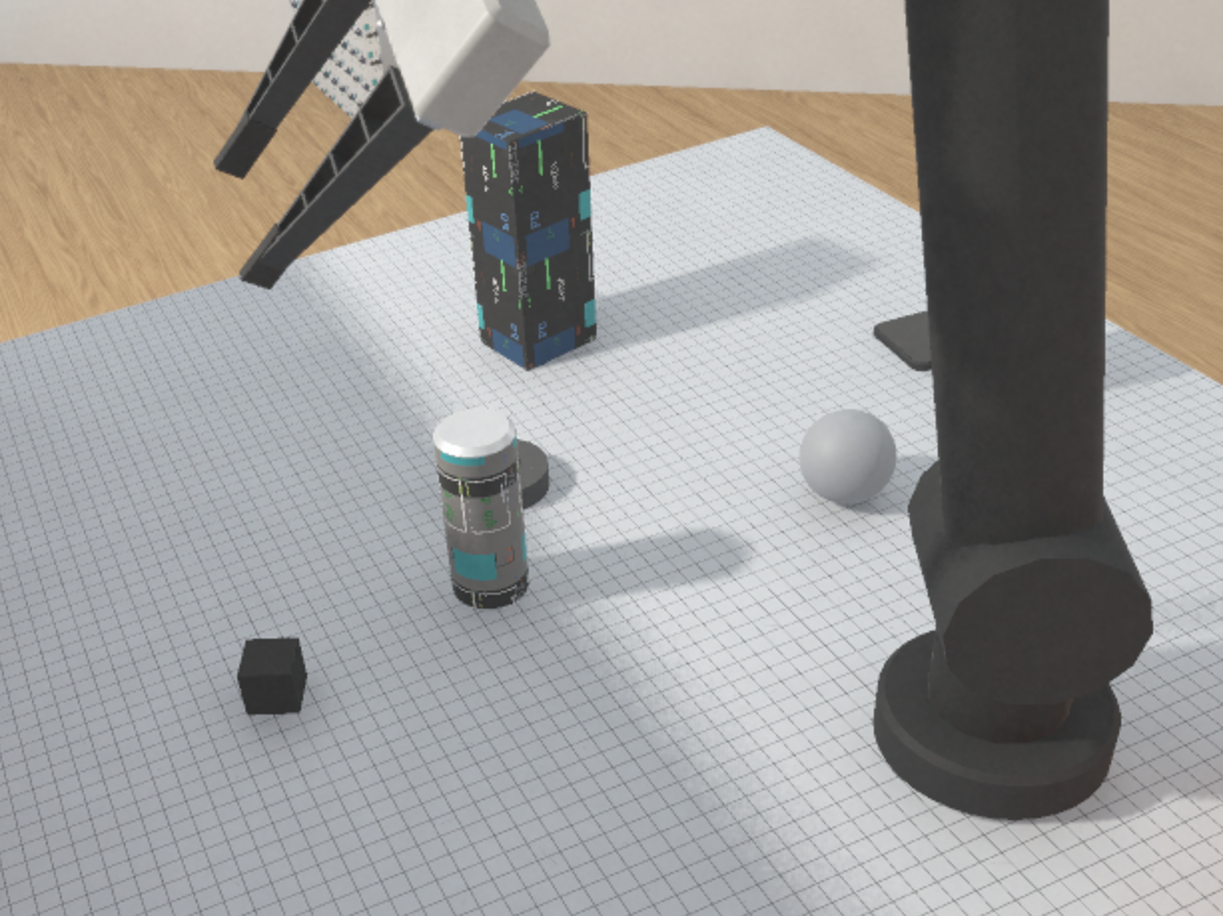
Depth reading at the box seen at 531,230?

approx. 112.4cm

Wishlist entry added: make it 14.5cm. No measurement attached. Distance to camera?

approx. 112.4cm

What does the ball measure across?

approx. 6.5cm

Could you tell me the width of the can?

approx. 5cm

